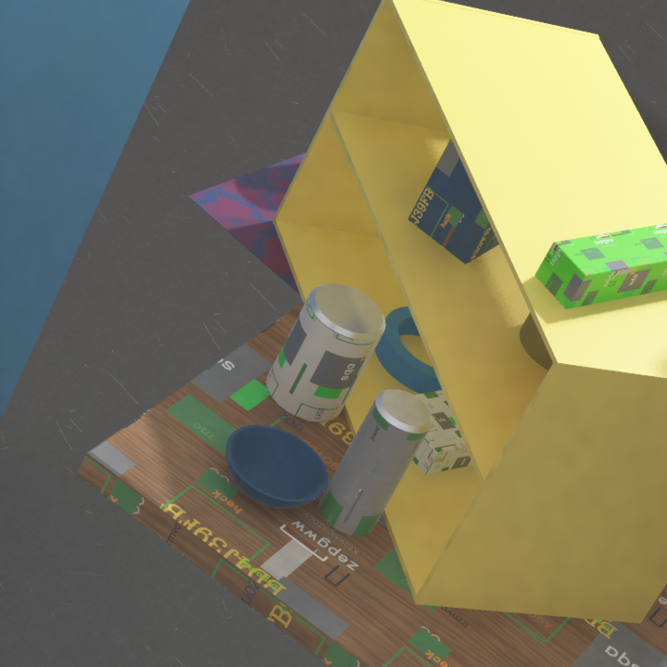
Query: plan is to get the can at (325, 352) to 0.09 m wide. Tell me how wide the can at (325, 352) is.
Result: 0.07 m
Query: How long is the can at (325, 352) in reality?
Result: 0.13 m
